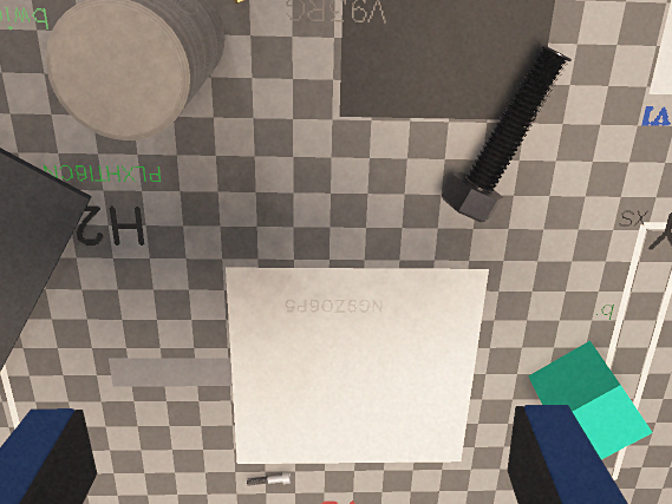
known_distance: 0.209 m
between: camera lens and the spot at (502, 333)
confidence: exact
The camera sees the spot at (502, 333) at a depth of 0.209 m.
